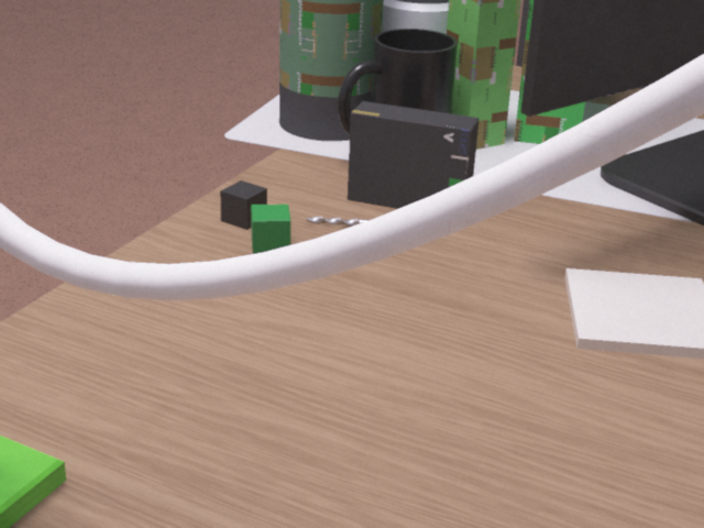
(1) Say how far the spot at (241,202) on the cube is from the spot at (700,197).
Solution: 35.2 centimeters
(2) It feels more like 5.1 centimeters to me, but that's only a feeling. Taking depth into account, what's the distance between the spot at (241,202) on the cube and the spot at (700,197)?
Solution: 35.2 centimeters
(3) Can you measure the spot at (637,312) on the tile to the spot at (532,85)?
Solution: 15.6 centimeters
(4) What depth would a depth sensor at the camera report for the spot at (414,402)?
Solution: 59 centimeters
